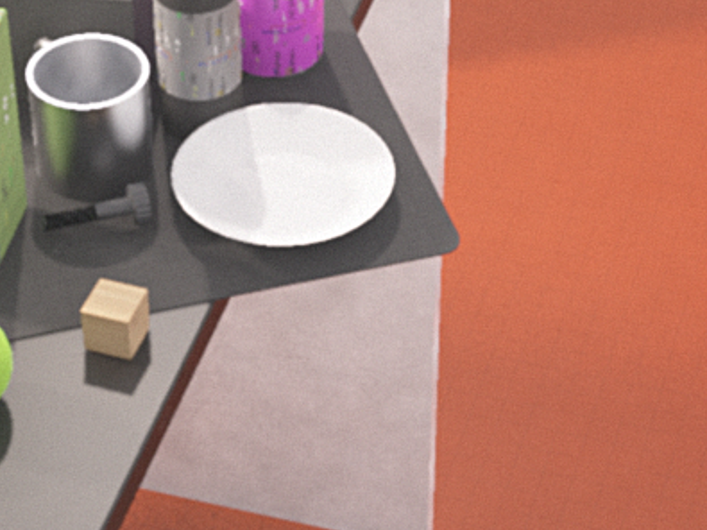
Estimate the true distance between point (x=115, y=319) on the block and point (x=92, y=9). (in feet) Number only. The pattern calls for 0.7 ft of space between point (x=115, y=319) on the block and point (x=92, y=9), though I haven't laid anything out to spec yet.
0.9
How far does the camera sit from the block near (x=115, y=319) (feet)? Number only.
5.5
